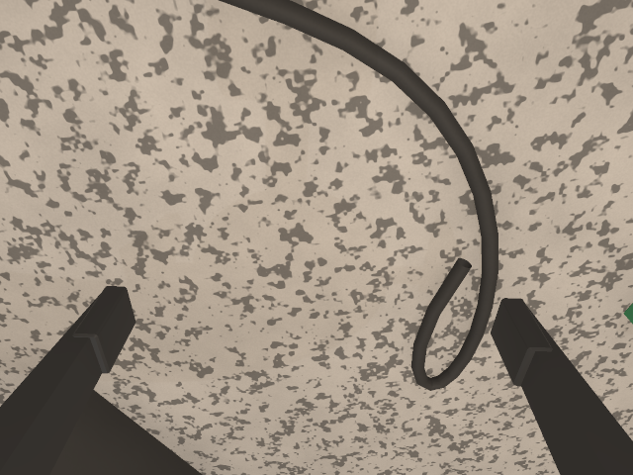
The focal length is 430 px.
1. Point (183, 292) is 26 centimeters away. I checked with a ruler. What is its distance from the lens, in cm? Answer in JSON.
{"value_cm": 26}
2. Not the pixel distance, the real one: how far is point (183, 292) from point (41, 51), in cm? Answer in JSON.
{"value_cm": 14.1}
